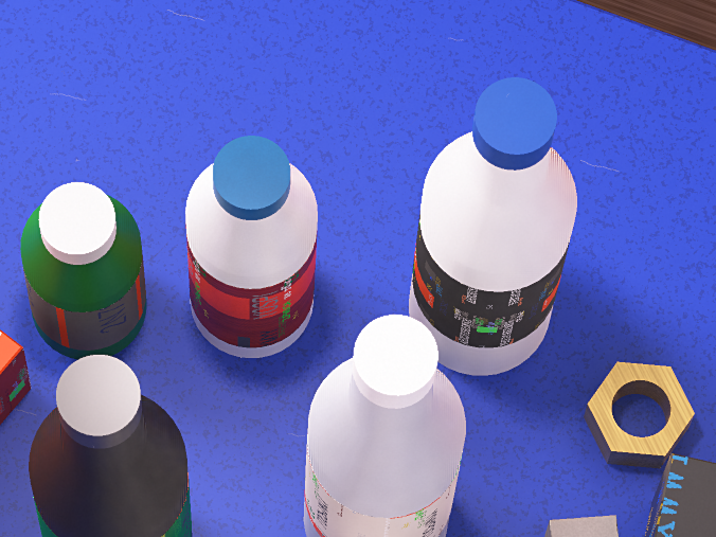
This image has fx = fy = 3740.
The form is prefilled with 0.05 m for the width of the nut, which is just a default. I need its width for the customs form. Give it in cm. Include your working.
Depth ≈ 154.2 cm
Opposite edges: (599, 388), (678, 442)
Apparent size = √((678 - 599)² + (442 - 388)²) = 96 px
Physical size = depth × apparent size / focal length = 154.2 × 96 / 3740 = 4.0 cm
